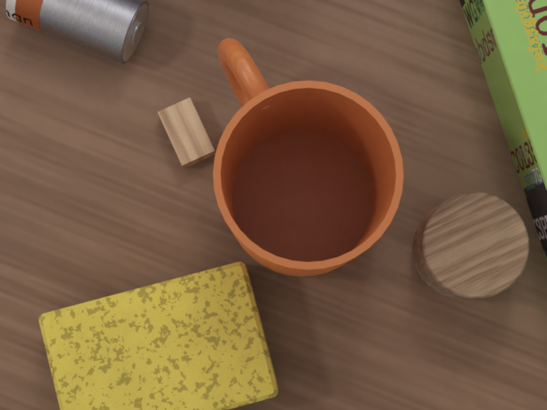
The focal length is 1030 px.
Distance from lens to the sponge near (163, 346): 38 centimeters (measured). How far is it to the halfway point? 19 centimeters.
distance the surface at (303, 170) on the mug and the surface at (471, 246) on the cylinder 7.4 centimeters.
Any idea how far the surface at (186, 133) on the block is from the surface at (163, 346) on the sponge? 8.4 centimeters.
